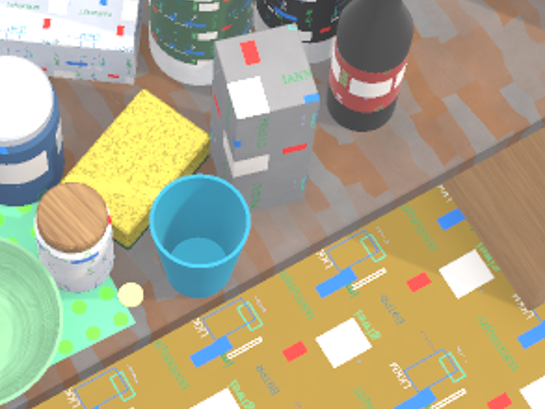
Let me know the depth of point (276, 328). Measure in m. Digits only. 2.31
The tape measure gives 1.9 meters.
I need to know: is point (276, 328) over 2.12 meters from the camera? no
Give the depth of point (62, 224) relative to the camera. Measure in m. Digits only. 1.28
